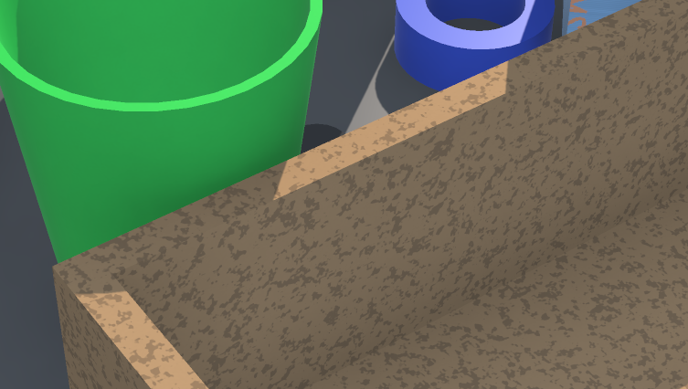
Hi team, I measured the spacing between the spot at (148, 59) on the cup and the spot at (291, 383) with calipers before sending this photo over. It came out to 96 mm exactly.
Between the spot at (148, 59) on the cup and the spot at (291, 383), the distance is 96 mm.
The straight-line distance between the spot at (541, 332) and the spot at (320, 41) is 146 mm.
